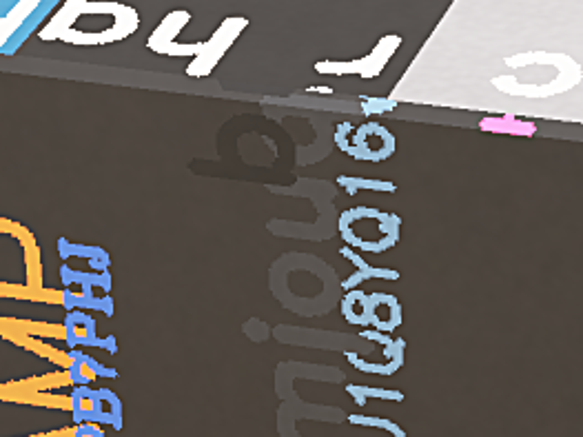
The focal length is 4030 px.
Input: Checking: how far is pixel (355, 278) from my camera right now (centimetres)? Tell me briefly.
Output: Somewhere near 24.2 cm.
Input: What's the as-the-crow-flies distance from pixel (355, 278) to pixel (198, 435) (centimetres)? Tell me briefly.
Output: Estimated: 1.7 cm.
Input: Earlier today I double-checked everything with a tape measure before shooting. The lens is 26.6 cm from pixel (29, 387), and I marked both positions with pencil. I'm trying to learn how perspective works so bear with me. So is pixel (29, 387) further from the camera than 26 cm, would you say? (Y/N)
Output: Y
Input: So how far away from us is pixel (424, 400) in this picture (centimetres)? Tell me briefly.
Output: 25.6 cm from the camera.
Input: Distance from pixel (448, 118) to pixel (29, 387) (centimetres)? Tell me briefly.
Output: Straight line: 3.8 cm.
